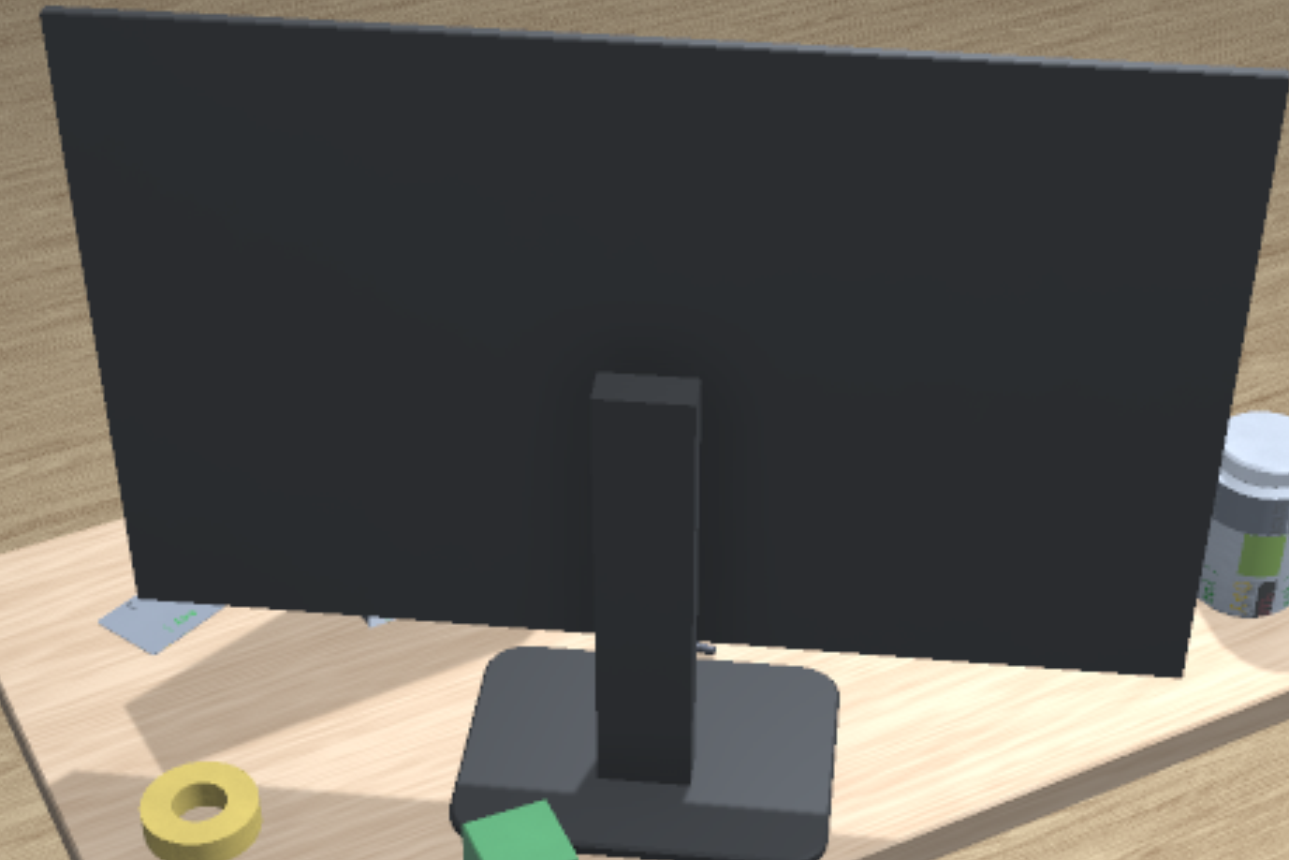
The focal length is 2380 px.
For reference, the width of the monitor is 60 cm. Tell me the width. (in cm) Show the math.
Real size = 60.0 cm (as stated)
No estimate is needed, so the answer is 60.0 cm.
